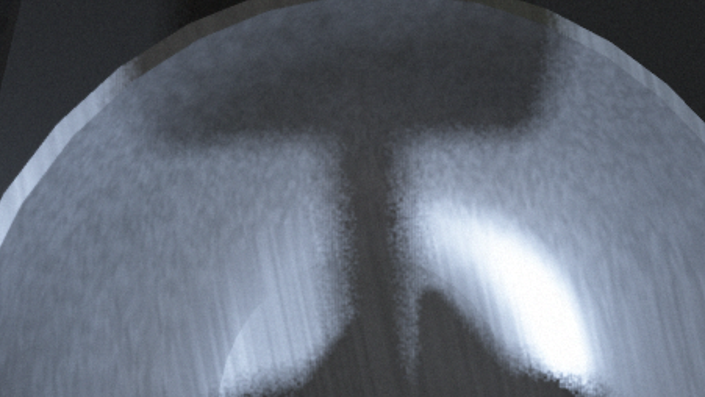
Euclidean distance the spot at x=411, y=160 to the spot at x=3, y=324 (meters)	0.086
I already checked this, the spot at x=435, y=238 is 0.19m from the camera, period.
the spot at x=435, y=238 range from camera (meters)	0.19
